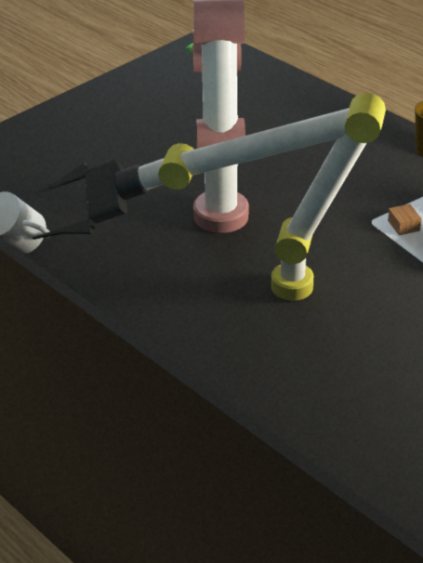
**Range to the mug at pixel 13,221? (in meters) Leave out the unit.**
2.14

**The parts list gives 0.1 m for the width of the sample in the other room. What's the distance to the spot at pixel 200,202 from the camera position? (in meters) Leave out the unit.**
2.29

